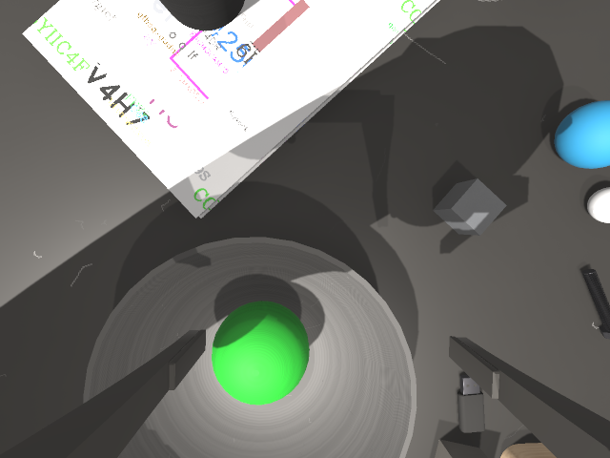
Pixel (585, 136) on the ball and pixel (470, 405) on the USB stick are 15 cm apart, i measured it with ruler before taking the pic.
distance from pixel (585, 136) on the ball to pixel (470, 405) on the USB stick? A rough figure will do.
15 cm
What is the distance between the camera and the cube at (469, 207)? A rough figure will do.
15 cm
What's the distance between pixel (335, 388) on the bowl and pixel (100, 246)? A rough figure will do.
15 cm
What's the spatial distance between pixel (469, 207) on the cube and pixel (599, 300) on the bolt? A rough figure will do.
10 cm
